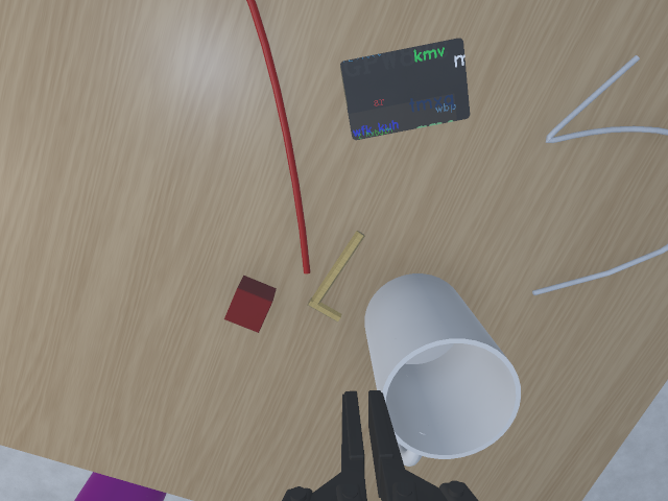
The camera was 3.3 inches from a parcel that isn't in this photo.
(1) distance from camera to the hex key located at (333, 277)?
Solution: 13.4 inches.
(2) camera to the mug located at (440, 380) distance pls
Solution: 13.4 inches.
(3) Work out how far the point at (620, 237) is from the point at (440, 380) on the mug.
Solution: 7.1 inches.
